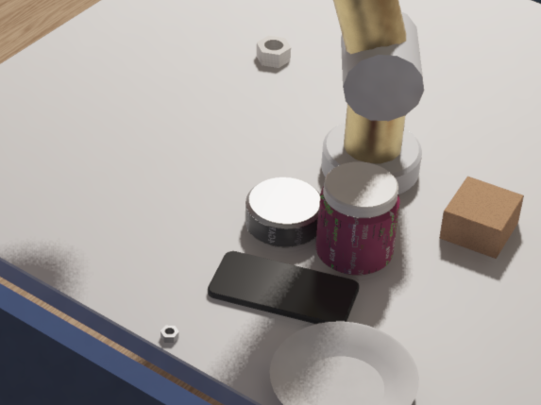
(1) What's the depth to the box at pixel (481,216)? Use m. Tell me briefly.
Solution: Roughly 1.51 metres.
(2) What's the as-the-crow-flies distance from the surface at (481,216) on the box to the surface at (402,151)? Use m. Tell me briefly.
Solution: Close to 0.14 metres.
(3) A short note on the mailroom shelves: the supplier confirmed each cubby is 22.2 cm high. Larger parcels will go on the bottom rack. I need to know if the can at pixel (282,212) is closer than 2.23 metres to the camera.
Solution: Yes.
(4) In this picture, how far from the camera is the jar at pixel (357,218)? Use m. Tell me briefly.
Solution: Around 1.44 metres.
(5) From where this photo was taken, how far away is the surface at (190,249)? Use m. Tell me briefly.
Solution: It's 1.51 metres away.
